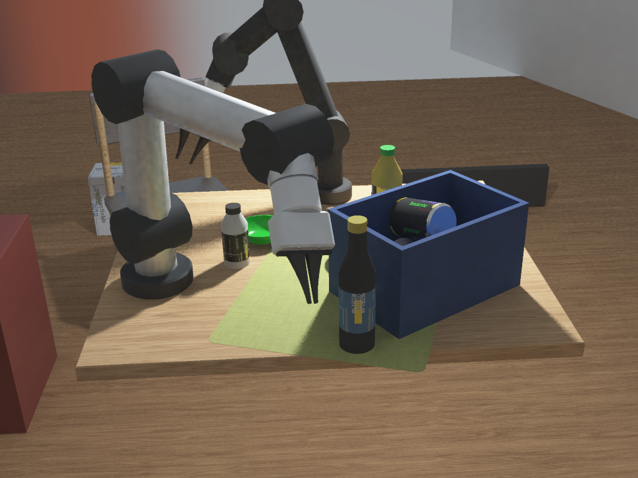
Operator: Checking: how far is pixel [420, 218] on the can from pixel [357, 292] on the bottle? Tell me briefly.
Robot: It comes to 0.8 ft.
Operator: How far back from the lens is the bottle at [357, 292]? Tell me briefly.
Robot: It's 4.1 ft away.
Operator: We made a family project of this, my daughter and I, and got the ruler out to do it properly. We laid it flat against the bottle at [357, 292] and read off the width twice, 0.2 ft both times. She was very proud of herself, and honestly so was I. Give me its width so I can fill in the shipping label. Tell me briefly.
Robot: From what you told me, 0.2 ft.
